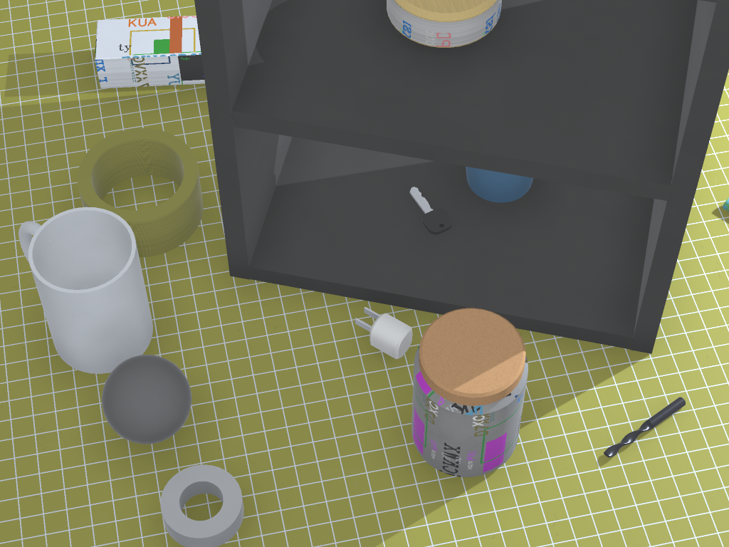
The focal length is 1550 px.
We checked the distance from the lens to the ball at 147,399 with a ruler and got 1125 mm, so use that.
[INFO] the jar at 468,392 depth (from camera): 1063 mm.
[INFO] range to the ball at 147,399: 1125 mm.
